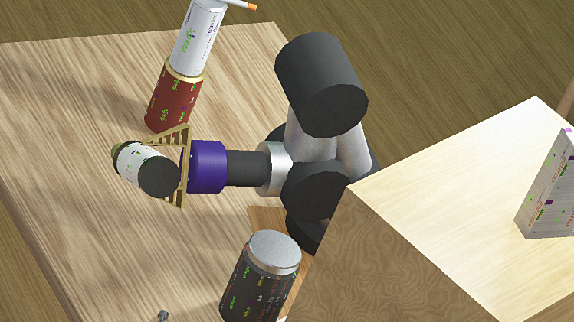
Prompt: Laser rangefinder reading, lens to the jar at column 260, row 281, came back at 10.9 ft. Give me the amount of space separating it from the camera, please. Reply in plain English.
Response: From what you told me, 10.9 ft.

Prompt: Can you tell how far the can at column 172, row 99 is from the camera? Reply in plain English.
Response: That's 11.9 ft.

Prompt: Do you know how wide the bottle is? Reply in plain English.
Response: 0.2 ft

